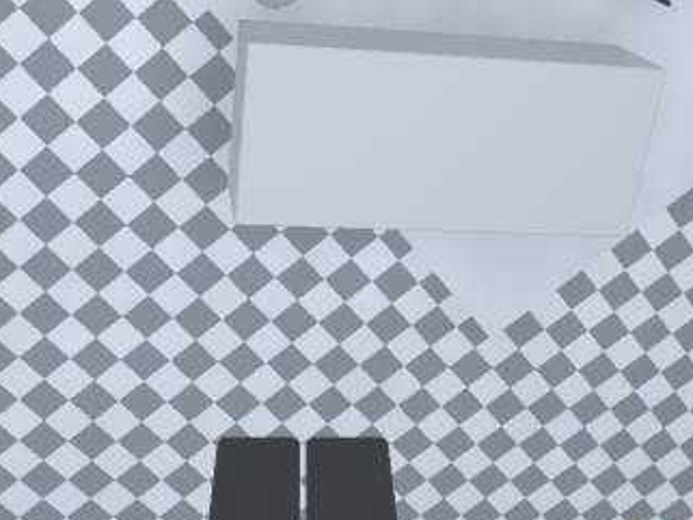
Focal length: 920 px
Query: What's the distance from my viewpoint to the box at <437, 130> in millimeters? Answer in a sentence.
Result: The camera is separated from the box at <437, 130> by 343 mm.
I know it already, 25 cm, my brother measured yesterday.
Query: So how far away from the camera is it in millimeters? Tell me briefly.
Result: The box at <437, 130> sits 250 mm from the camera.
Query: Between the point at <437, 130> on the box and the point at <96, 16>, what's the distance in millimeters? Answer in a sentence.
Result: In the real scene, the point at <437, 130> on the box and the point at <96, 16> are separated by 101 mm, point to point.
